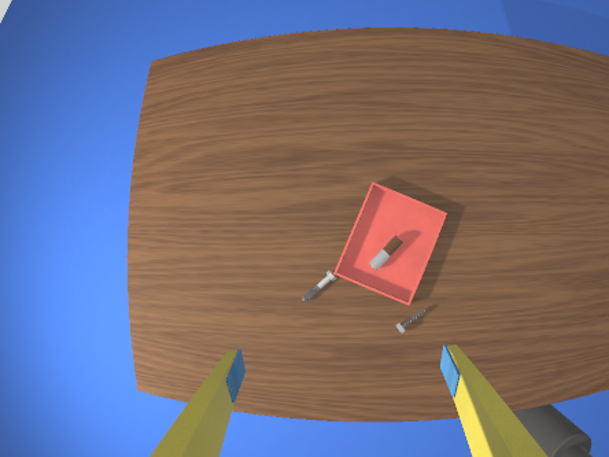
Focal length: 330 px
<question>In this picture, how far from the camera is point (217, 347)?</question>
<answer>46.1cm</answer>
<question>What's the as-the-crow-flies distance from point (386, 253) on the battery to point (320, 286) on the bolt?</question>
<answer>9.6cm</answer>
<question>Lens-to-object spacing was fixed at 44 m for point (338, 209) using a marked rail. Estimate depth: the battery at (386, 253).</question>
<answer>40.7cm</answer>
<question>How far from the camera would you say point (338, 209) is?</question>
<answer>44 m can't be right. It looks like about 44.1cm.</answer>
